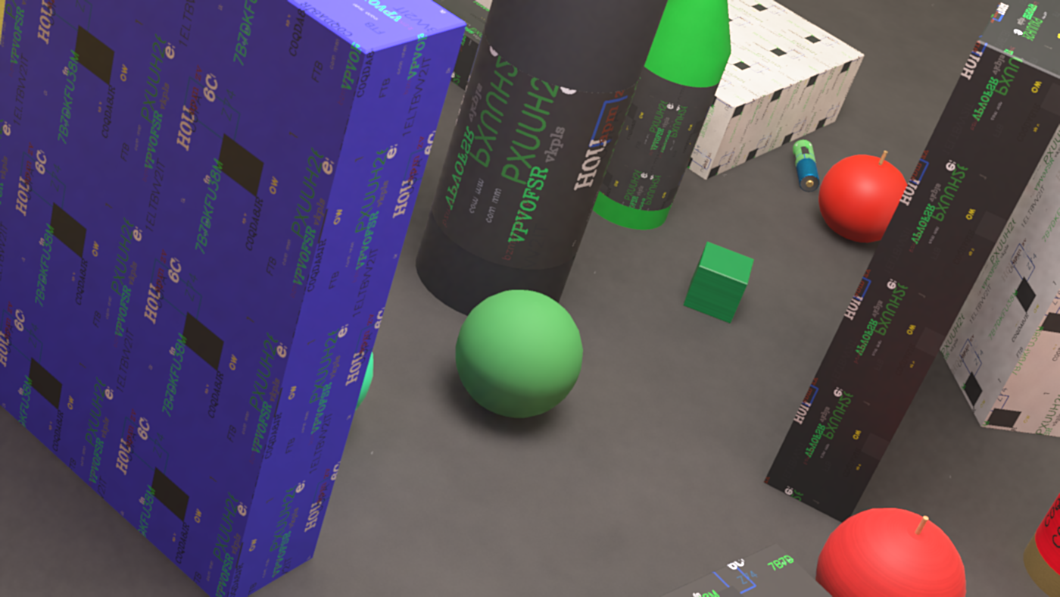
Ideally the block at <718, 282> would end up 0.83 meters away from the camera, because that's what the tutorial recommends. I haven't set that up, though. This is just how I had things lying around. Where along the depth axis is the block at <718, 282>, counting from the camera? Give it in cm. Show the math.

Actual size ≈ 3.2 cm
Endpoints: (694, 273), (744, 292)
Apparent size = √((744 − 694)² + (292 − 273)²) = 53 px
Focal length ≈ 1680 px
Distance from the camera = focal length × actual size / apparent size = 1680 × 3.2 / 53 = 101.4 cm
